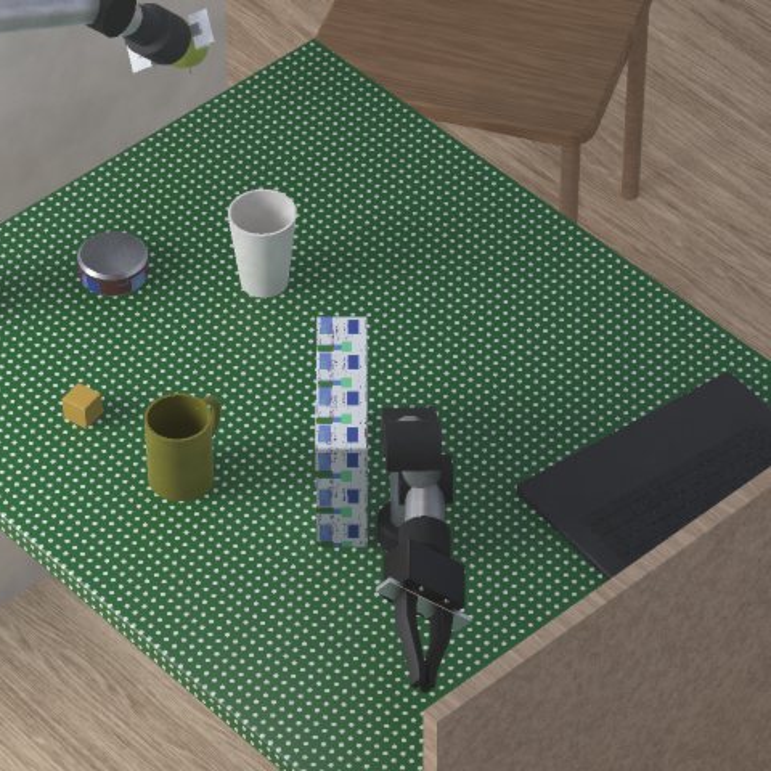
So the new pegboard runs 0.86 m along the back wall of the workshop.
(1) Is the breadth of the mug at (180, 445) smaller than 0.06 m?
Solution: No.
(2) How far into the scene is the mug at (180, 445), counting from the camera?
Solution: 4.57 m.
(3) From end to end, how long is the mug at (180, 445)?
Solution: 0.12 m.
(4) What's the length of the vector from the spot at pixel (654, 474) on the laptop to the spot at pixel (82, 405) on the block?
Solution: 0.66 m.
